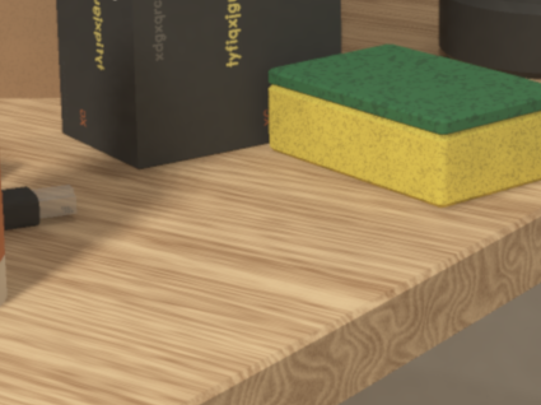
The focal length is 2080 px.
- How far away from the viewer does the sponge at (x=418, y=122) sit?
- about 771 mm
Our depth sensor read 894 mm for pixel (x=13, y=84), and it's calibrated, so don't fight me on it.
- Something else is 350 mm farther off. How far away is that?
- 1244 mm
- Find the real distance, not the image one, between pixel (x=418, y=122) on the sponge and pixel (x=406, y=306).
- about 93 mm
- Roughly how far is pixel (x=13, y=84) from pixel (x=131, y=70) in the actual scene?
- about 127 mm
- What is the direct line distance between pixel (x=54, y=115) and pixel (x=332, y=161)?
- about 145 mm
